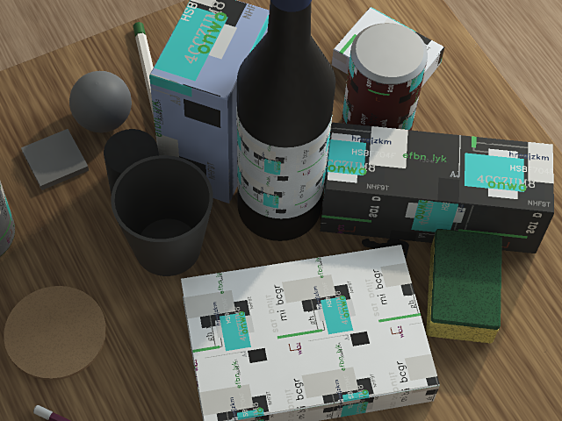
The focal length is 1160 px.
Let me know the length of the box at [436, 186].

7.6 in

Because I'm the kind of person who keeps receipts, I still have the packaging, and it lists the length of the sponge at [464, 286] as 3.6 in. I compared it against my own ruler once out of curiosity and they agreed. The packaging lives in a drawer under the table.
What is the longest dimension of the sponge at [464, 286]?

3.6 in

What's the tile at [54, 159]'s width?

1.8 in

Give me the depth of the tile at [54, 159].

41.1 in

